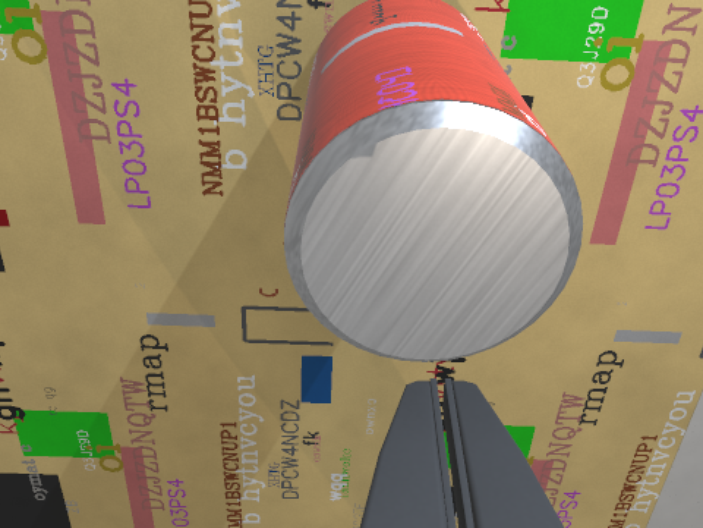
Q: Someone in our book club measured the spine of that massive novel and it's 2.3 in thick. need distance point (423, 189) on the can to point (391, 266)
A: approximately 0.8 in
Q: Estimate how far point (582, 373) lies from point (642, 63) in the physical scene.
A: approximately 5.7 in
